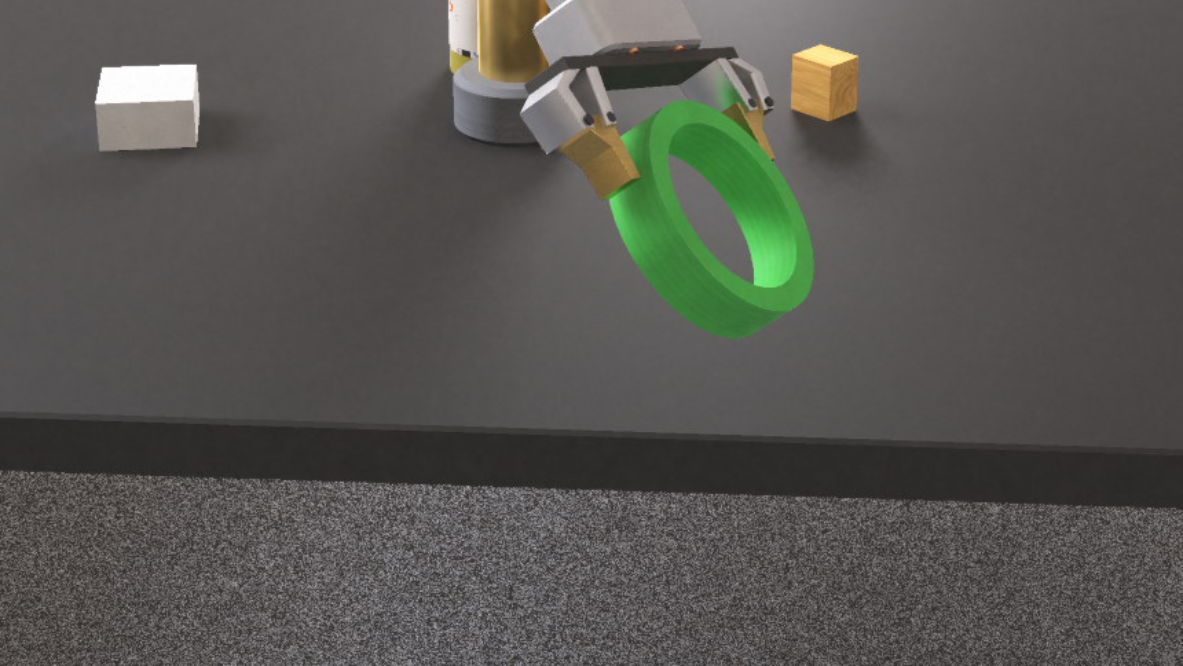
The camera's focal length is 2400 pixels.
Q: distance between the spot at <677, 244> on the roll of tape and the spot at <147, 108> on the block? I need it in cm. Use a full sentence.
The distance from the spot at <677, 244> on the roll of tape to the spot at <147, 108> on the block is 51.3 cm.
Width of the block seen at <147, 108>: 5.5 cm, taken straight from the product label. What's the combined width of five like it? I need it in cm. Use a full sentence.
Going by the figure you gave, it's 27.5 cm.
